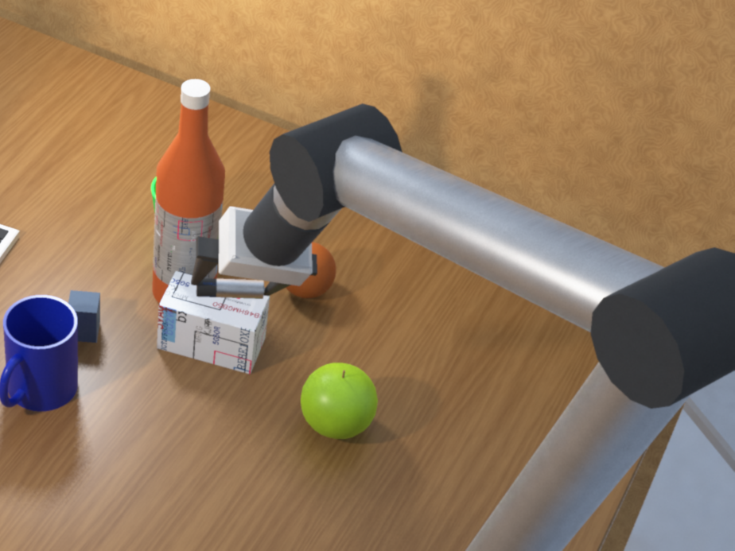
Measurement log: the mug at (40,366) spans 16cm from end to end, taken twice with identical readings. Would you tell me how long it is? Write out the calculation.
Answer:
Actual size ≈ 16.0 cm (given)
So the length is 16.0 cm.
